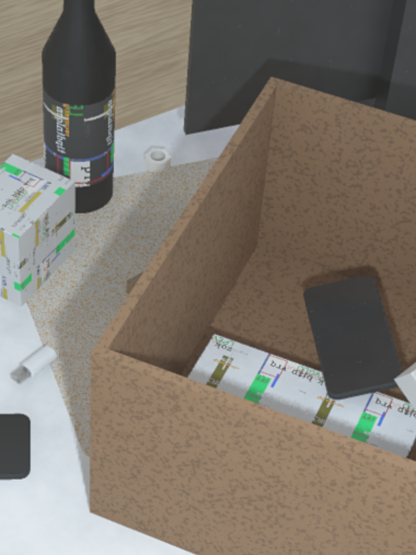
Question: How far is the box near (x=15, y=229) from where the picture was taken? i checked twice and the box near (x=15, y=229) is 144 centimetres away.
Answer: 144 centimetres.

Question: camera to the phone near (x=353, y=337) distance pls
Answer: 137.8 centimetres.

